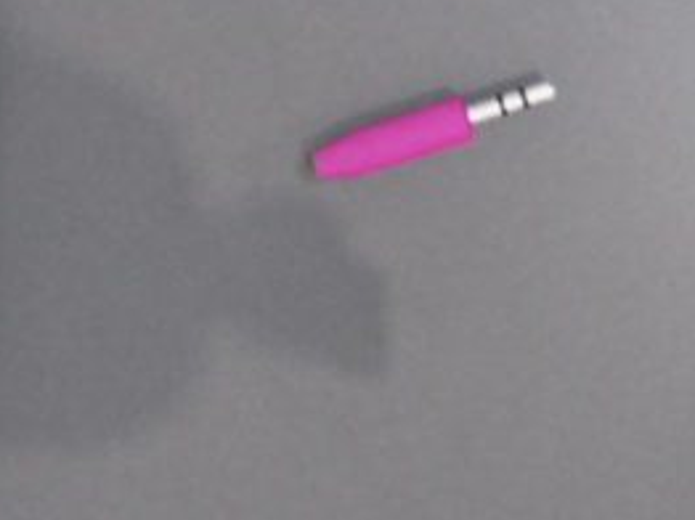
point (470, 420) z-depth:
0.2 m
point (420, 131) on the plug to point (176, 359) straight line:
0.057 m
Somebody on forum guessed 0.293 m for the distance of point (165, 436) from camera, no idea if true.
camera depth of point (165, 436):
0.206 m
